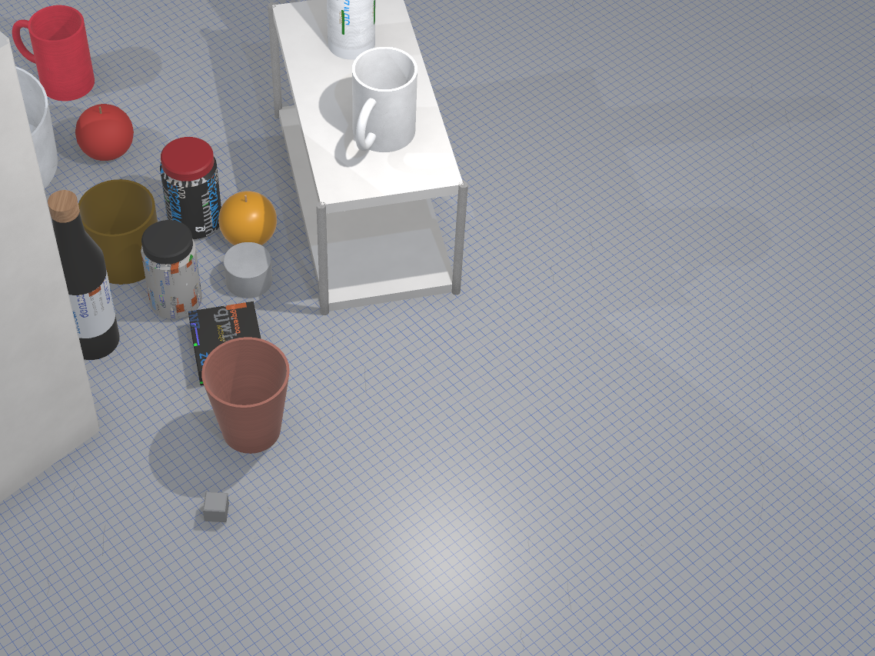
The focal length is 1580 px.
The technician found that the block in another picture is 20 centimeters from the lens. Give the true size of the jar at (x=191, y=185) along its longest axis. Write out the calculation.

Depth ≈ 185.4 cm
Edge pixels: (184, 137), (197, 238)
Size in the image = √((197 - 184)² + (238 - 137)²) = 102 px
True size = depth × size in the image / focal length = 185.4 × 102 / 1580 = 12.0 cm
